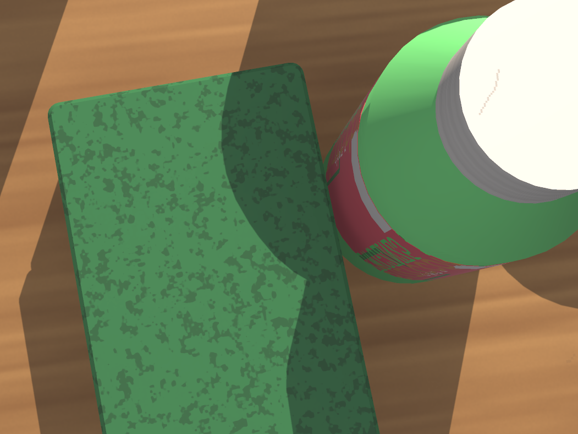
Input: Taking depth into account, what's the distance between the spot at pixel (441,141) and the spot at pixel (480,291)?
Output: 9.2 centimeters
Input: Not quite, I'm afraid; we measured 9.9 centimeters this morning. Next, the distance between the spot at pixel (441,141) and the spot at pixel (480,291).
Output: 9.9 centimeters
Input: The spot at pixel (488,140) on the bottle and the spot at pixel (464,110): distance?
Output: 0.6 centimeters
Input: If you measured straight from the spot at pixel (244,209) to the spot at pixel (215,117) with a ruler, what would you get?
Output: 2.3 centimeters
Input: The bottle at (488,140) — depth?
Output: 13.5 centimeters
